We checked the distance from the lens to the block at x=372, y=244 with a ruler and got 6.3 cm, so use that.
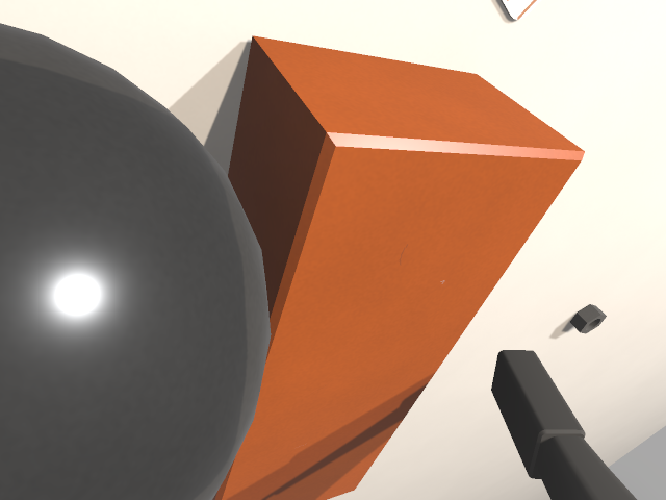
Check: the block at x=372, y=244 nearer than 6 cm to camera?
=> no
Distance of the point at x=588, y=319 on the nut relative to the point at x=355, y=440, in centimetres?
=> From the point at x=588, y=319 on the nut to the point at x=355, y=440 it is 12.8 cm.
